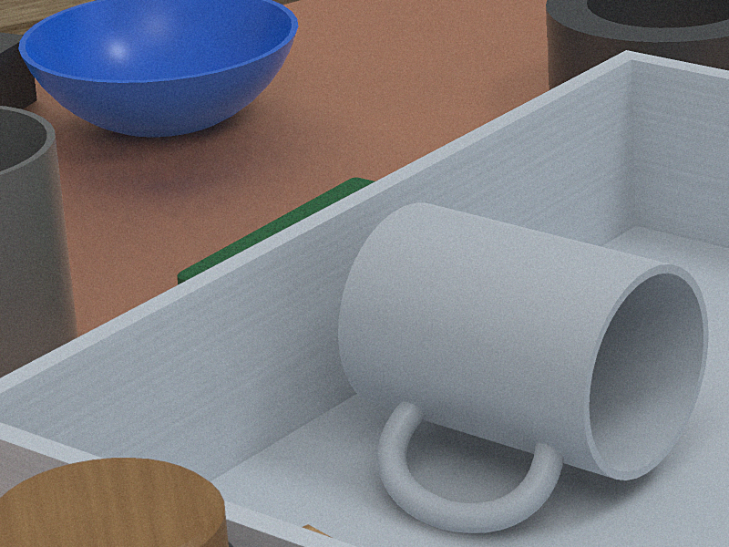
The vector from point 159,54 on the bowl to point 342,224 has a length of 37.2 cm.
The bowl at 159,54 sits 136.4 cm from the camera.
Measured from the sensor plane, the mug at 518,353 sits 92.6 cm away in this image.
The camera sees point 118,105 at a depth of 126.6 cm.
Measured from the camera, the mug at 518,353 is 92.6 cm away.
